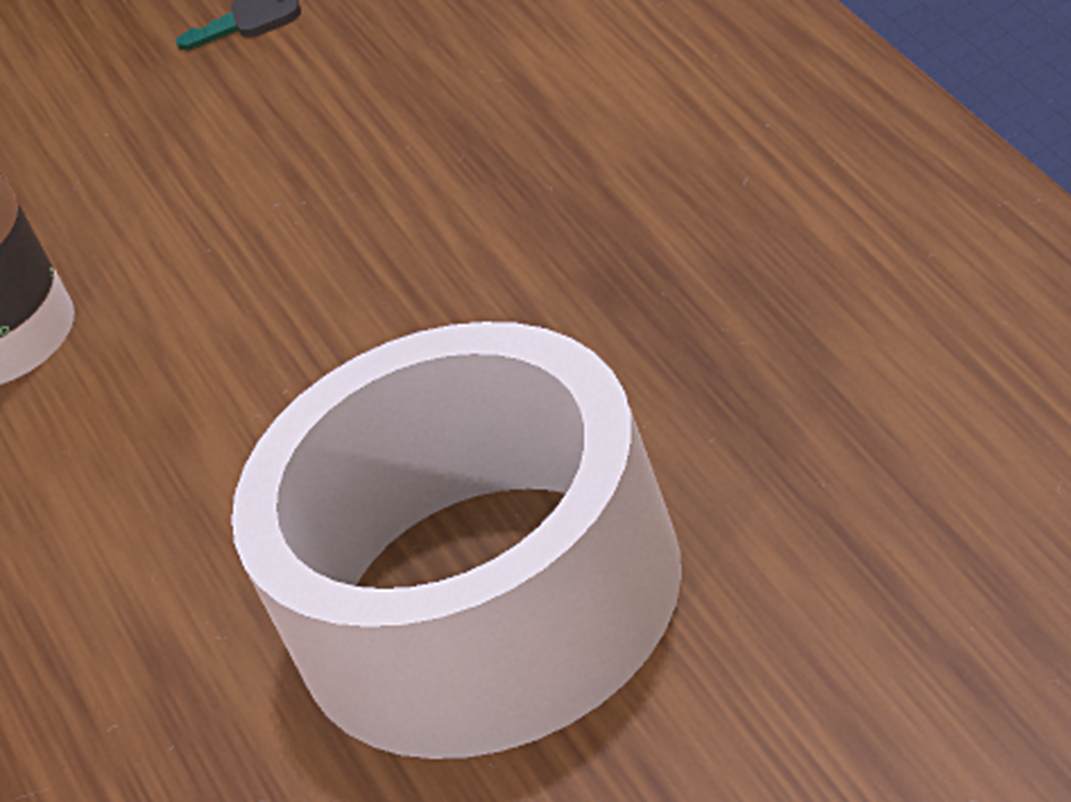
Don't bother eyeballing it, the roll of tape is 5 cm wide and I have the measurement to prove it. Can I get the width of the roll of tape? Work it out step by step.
Actual size ≈ 5.0 cm (as stated)
So the width is 5.0 cm.
